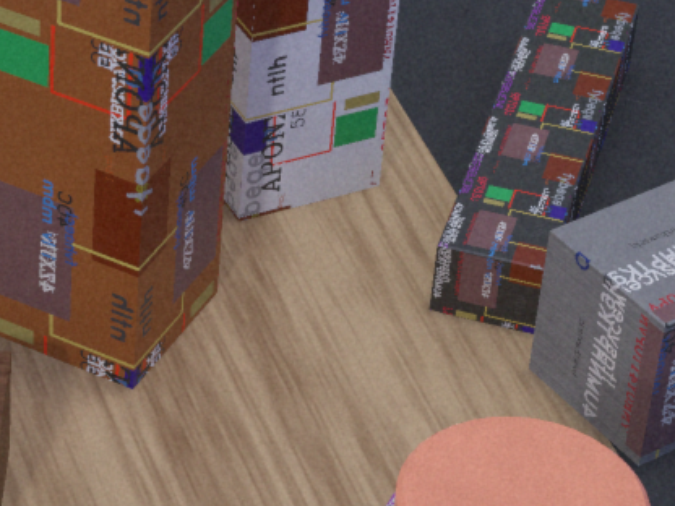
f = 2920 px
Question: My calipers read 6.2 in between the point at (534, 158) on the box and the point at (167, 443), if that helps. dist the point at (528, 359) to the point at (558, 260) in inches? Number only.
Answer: 1.8

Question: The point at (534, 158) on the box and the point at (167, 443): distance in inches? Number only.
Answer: 6.2

